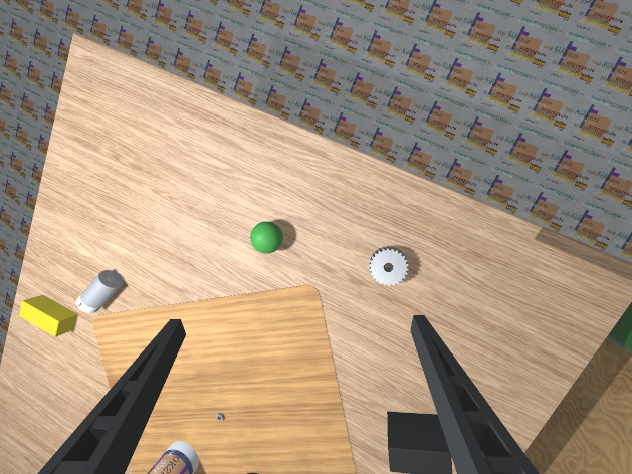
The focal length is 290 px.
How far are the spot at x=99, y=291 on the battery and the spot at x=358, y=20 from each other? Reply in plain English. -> The distance from the spot at x=99, y=291 on the battery to the spot at x=358, y=20 is 132.4 cm.
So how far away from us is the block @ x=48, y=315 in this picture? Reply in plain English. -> The block @ x=48, y=315 sits 44.3 cm from the camera.
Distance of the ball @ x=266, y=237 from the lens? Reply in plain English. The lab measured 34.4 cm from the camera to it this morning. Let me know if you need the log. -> The distance between the lens and the ball @ x=266, y=237 is 34.4 cm.
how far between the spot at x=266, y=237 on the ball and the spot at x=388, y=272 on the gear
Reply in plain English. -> In the real scene, the spot at x=266, y=237 on the ball and the spot at x=388, y=272 on the gear are separated by 14.6 cm, point to point.
